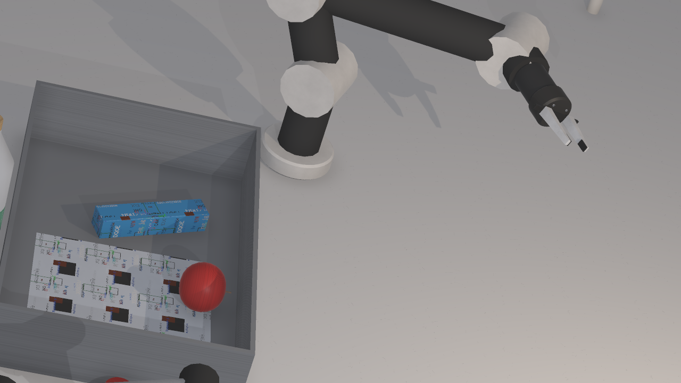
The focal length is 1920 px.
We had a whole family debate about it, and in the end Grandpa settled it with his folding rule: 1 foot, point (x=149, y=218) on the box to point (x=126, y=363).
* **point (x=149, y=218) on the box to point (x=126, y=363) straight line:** 1 foot
